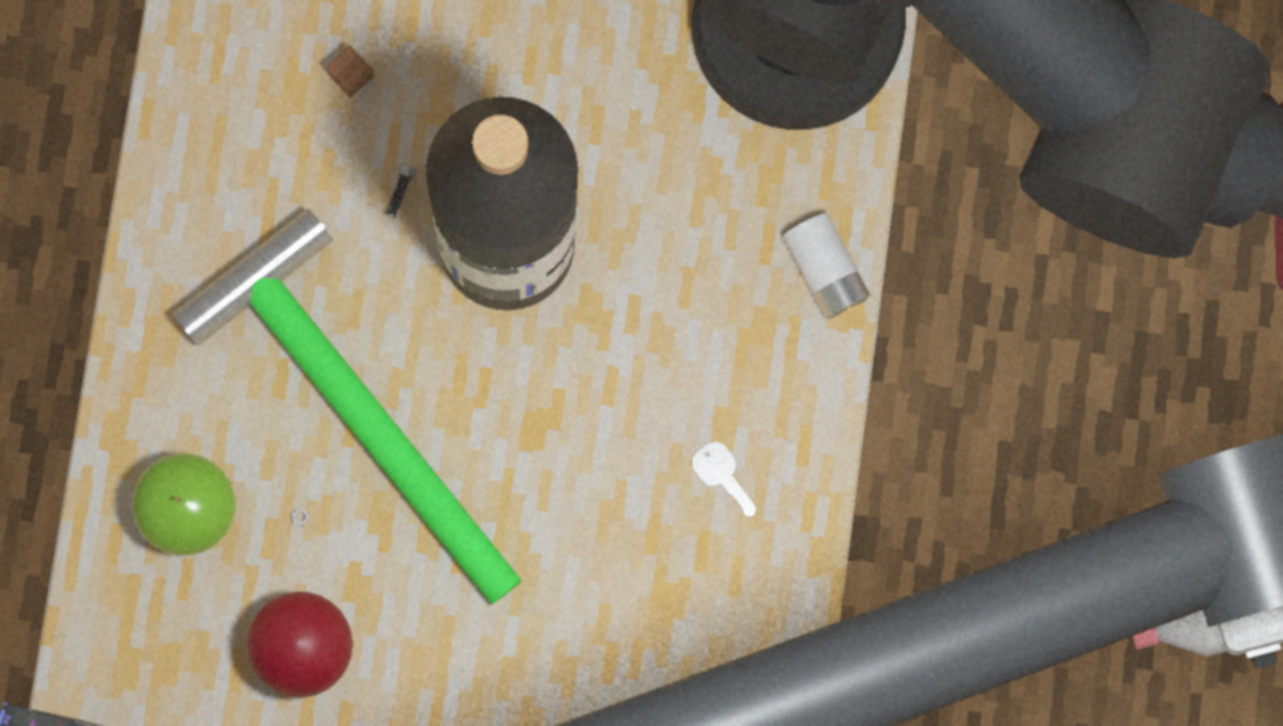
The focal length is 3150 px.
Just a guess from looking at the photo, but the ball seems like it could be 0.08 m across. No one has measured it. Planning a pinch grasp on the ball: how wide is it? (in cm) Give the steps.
Distance from the camera ≈ 195.1 cm
Edges: (245, 645), (351, 645)
Size in pixels = 351 - 245 = 106 px
Physical size = distance from the camera × size in pixels / focal length = 195.1 × 106 / 3150 = 6.6 cm
